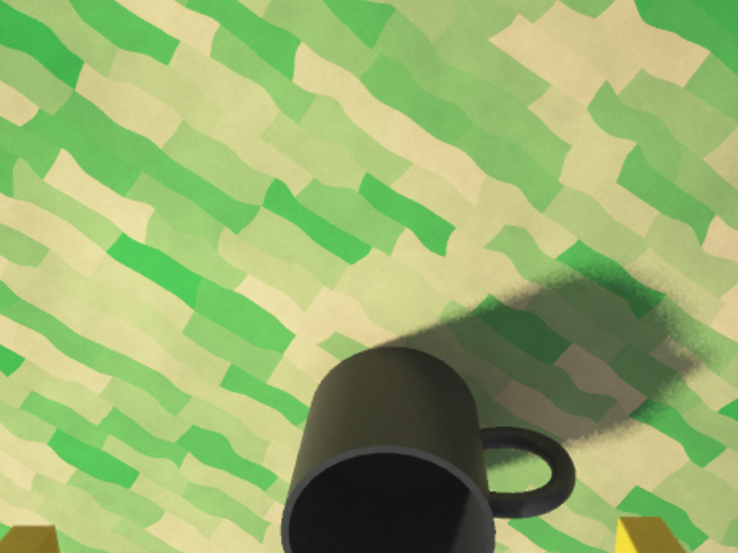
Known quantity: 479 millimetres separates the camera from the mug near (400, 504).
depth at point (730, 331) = 443 millimetres
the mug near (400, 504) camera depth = 479 millimetres
